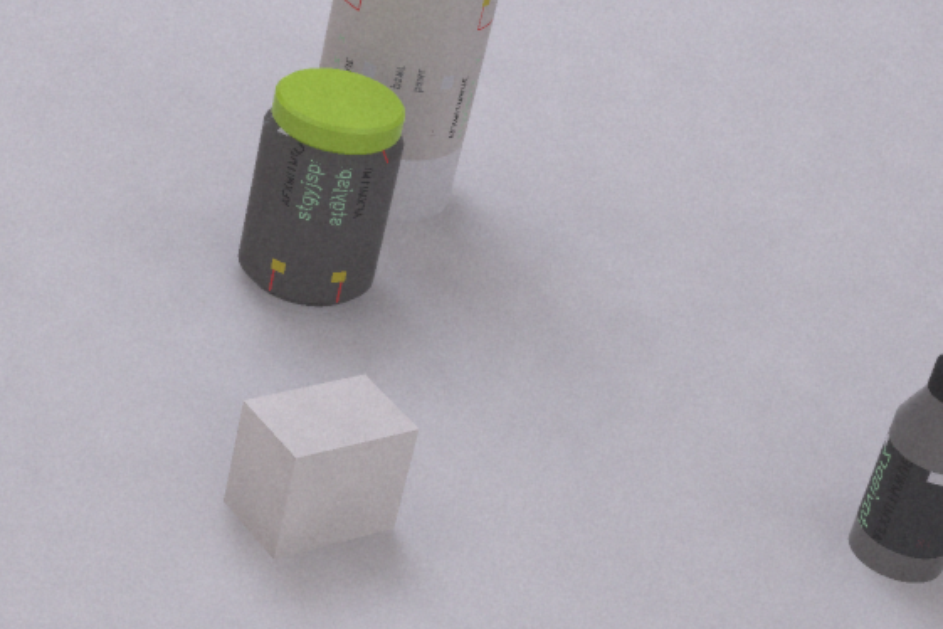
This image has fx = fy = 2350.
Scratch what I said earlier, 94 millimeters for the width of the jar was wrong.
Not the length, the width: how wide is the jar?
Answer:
Approximately 71 millimeters
